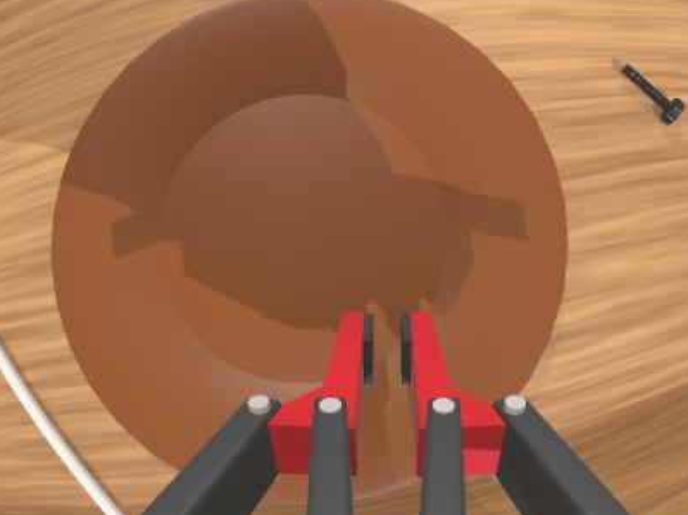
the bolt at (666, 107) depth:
14.9 cm
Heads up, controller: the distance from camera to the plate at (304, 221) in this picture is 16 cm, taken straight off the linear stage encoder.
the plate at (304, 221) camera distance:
16 cm
